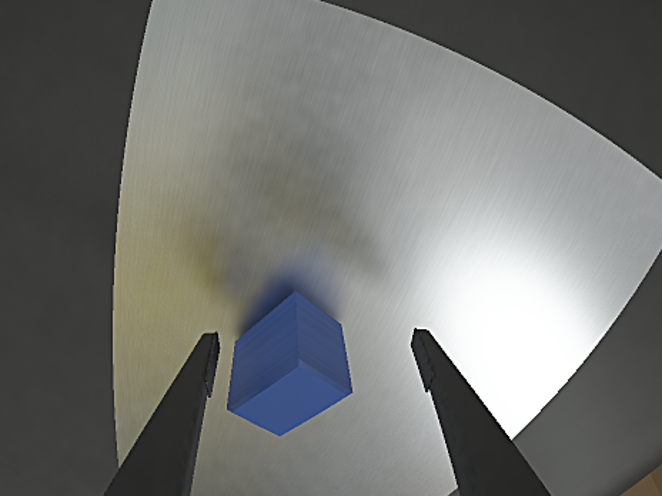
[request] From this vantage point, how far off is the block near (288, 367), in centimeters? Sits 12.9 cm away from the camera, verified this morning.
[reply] 12.9 cm from the camera.
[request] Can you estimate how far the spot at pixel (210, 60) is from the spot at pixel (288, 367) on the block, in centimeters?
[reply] Straight line: 10.3 cm.
